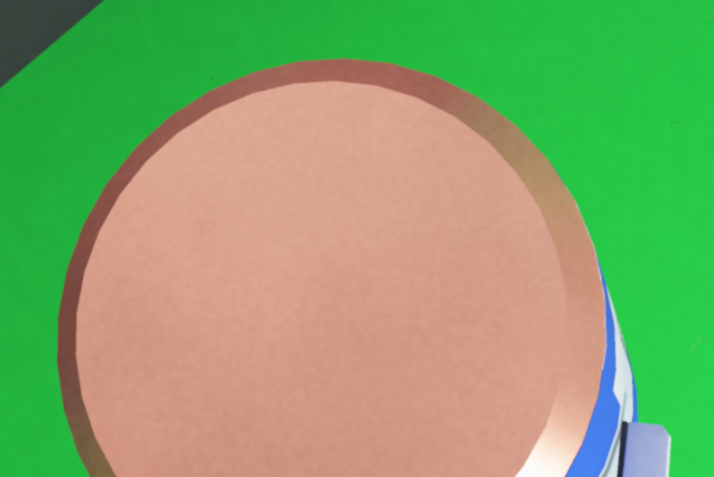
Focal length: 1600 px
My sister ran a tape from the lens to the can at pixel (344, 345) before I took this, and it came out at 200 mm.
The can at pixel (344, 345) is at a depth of 200 mm.
